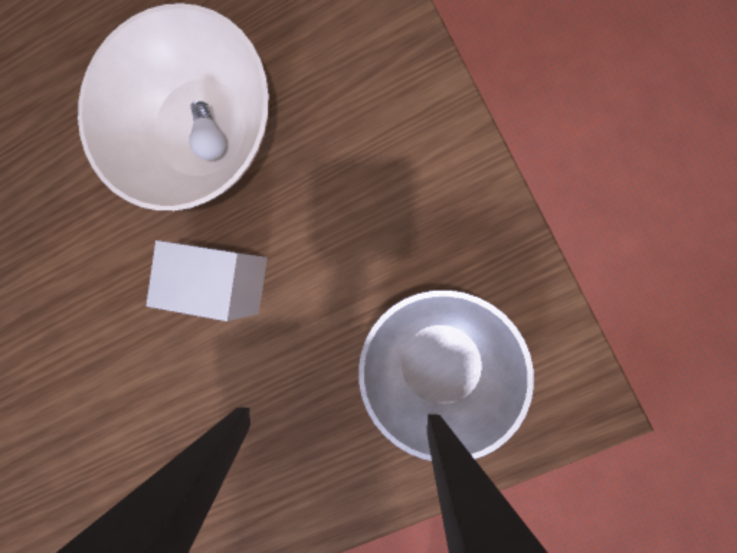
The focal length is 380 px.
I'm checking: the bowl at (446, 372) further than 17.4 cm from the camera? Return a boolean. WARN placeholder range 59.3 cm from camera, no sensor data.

True

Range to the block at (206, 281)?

22 cm

